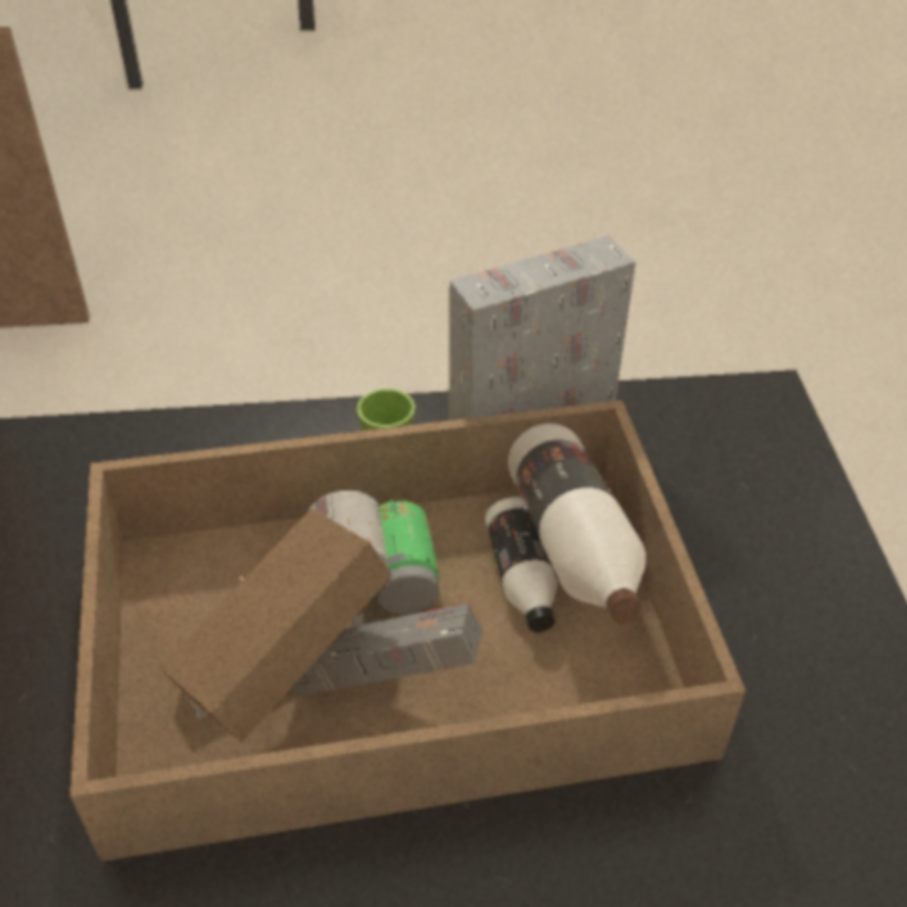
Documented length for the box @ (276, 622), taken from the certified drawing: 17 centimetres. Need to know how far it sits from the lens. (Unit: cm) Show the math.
Actual size ~ 17.0 cm (as stated)
Opposite edges: (199, 706), (355, 533)
Size in the image = sqrt((355 - 199)**2 + (706 - 533)**2) = 233 px
Focal length ~ 1140 px
Distance = focal length * actual size / size in the image = 1140 * 17.0 / 233 = 83.2 cm
